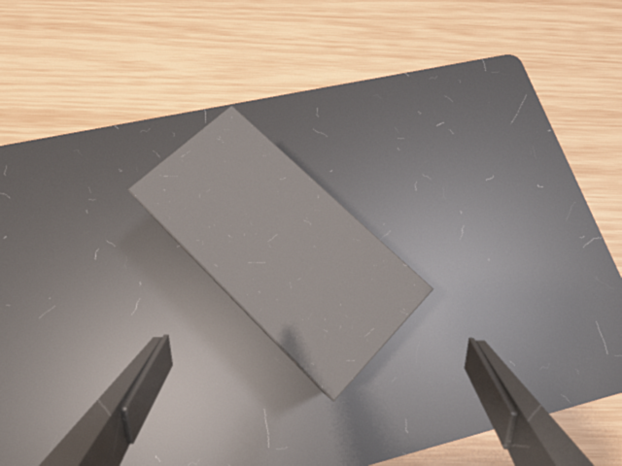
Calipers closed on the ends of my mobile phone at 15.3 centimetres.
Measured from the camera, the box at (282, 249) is 22.9 centimetres away.
